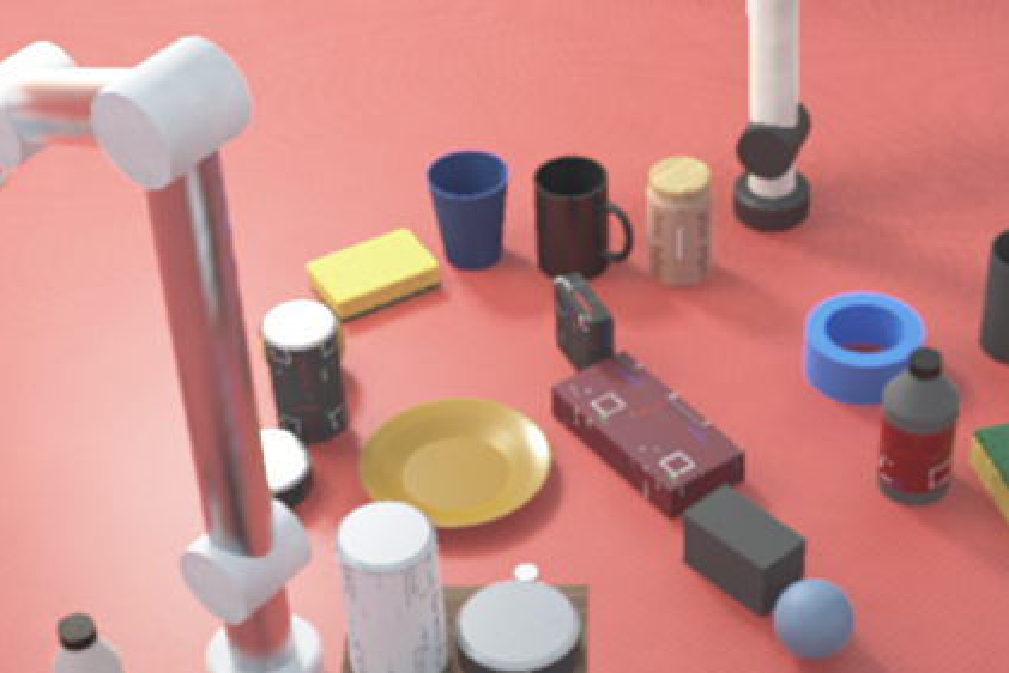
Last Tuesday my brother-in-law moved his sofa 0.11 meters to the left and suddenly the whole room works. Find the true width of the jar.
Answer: around 0.06 meters
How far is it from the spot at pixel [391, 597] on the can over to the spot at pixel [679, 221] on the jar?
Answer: around 0.83 meters
